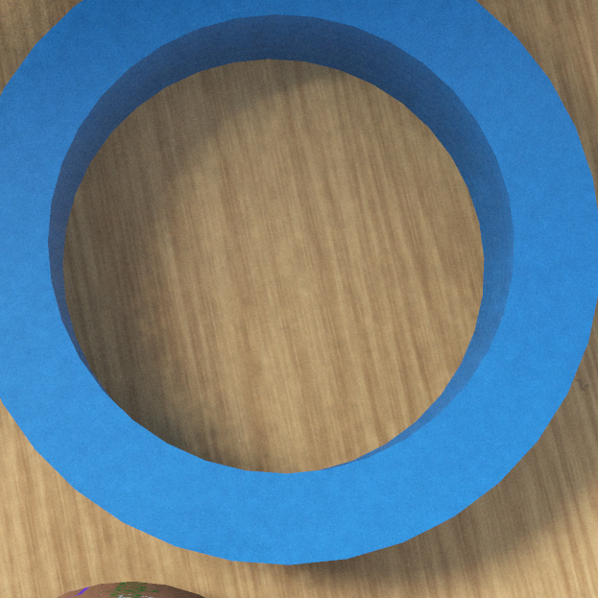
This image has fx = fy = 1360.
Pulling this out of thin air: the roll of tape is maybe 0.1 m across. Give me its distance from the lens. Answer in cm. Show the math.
Real size ≈ 10.4 cm
Endpoints: (56, 23), (506, 473)
Size in the image = √((506 - 56)² + (473 - 23)²) = 636 px
Distance = focal length · real size / size in the image = 1360 · 10.4 / 636 = 22.2 cm
